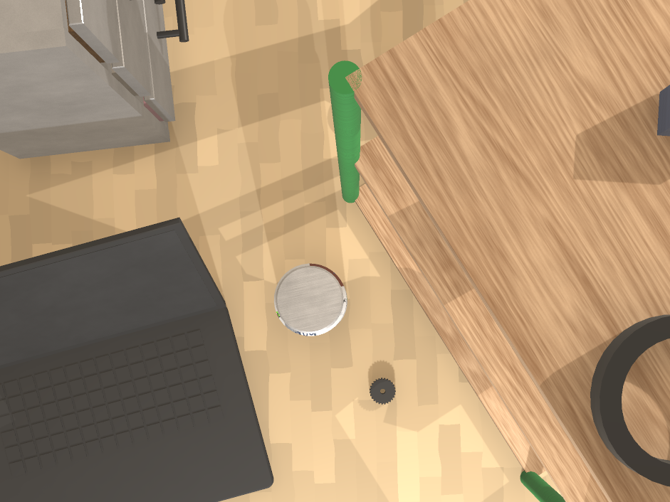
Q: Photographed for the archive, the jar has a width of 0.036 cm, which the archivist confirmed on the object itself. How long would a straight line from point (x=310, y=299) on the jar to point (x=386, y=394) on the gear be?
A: 18.7 cm.
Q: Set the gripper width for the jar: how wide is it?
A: Roughly 7.9 cm. The 0.036 cm figure must have the wrong number or unit.
